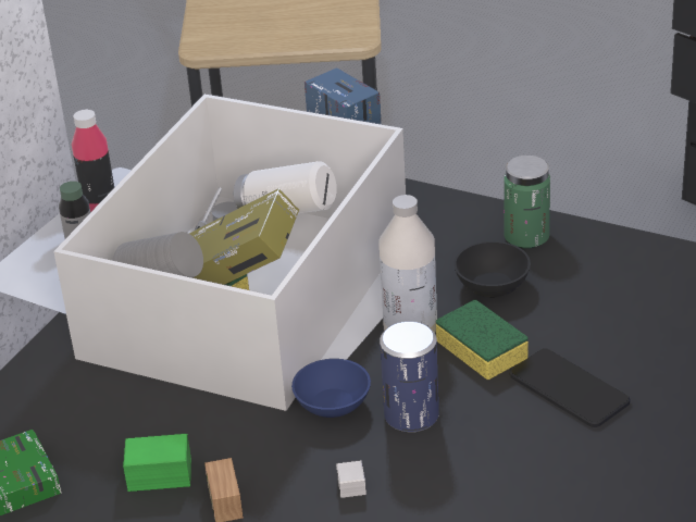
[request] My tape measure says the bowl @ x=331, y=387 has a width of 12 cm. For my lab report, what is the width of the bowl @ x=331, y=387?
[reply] 12 cm
